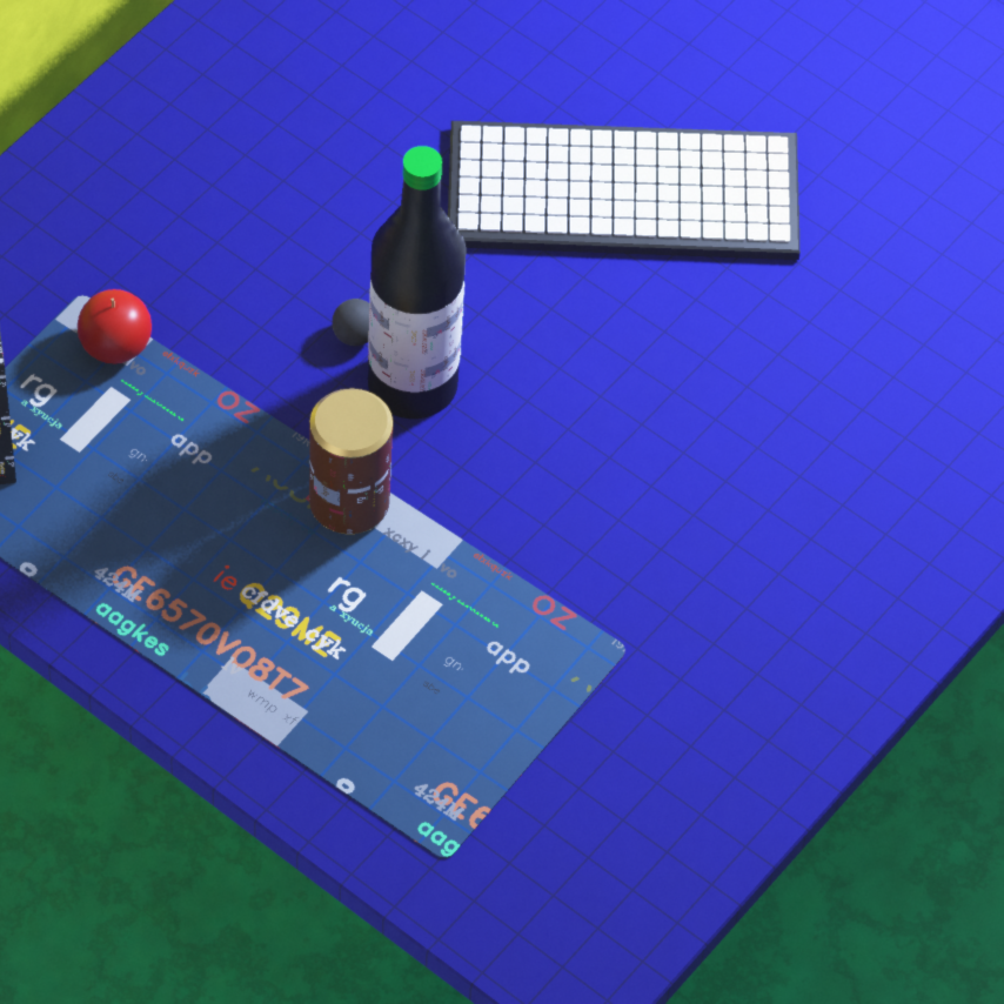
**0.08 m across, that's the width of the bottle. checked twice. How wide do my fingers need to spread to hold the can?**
0.07 m

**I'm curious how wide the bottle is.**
0.08 m

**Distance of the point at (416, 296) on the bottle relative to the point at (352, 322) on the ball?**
0.17 m

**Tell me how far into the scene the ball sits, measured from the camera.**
3.65 m

